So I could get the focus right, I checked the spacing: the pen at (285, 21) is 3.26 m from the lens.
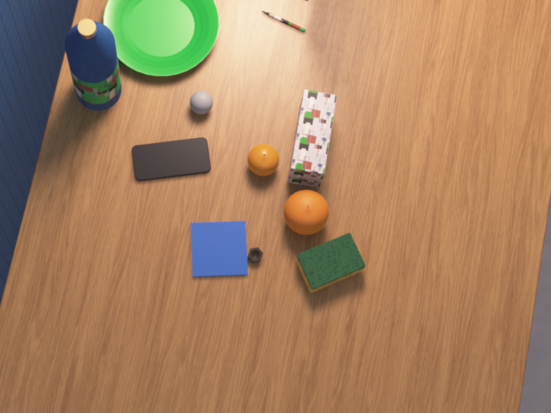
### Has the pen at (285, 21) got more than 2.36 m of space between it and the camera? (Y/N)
Y.

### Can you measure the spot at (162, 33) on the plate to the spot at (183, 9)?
Approximately 0.08 m.

